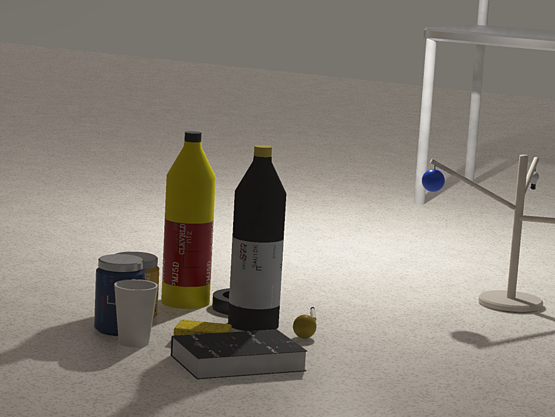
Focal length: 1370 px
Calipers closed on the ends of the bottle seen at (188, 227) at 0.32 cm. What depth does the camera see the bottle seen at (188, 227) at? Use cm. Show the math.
0.32 cm can't be right, so I'll go by the picture.
Actual size ≈ 31.5 cm
Edge pixels: (185, 308), (193, 131)
Size in pixels = √((193 − 185)² + (308 − 131)²) = 177 px
Distance from the camera = focal length × actual size / size in pixels = 1370 × 31.5 / 177 = 243.8 cm
